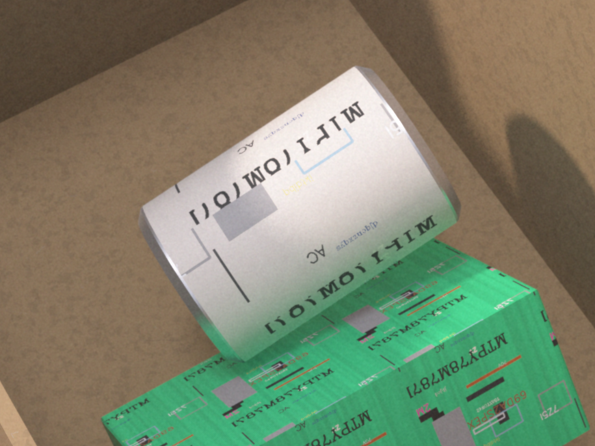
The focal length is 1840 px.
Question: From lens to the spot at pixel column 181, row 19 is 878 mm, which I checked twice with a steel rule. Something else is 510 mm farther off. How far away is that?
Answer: 1388 mm.

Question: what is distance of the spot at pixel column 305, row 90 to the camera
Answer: 870 mm.

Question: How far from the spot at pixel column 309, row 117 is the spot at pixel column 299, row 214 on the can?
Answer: 40 mm.

